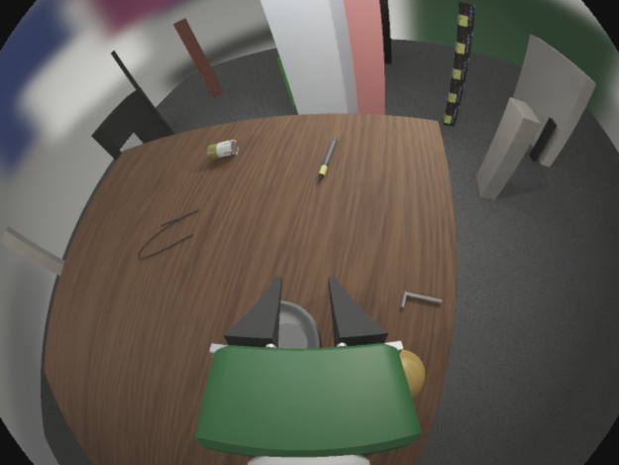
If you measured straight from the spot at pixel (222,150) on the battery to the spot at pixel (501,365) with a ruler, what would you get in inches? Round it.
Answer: 58 in
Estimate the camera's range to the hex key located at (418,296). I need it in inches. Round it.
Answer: 9 in
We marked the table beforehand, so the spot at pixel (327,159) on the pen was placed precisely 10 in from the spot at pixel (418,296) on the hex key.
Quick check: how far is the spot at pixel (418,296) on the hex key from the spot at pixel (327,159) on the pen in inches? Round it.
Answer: 10 in
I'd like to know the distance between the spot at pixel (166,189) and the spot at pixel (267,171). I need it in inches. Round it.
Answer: 11 in
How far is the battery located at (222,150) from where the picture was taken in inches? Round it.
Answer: 16 in
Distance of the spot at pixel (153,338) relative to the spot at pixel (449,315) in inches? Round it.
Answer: 18 in
